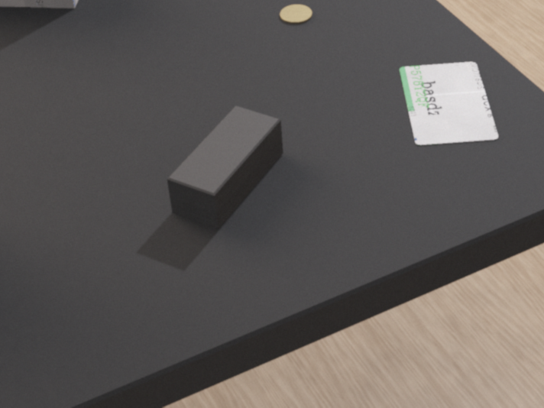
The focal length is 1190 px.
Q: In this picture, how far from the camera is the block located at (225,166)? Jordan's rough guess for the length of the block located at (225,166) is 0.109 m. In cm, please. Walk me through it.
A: Physical size ≈ 8.5 cm
Edges: (182, 216), (268, 115)
Size in the image = √((268 − 182)² + (216 − 115)²) = 133 px
Distance from the camera = focal length × physical size ÷ size in the image = 1190 × 8.5 ÷ 133 = 76.1 cm
